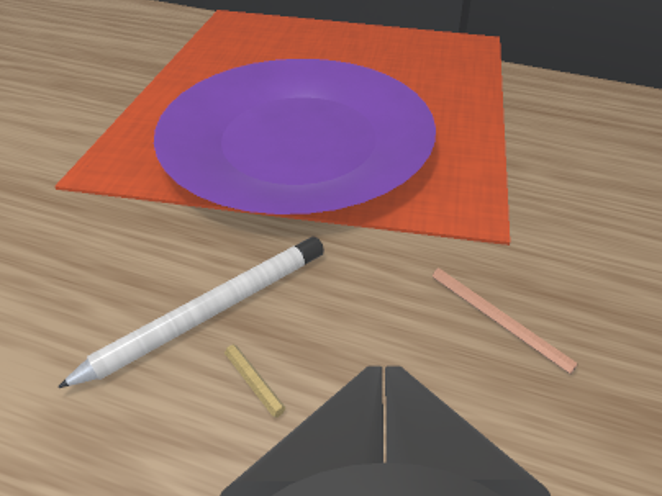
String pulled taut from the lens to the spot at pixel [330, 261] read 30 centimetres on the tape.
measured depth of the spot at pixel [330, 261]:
30 centimetres
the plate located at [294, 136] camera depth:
37 centimetres
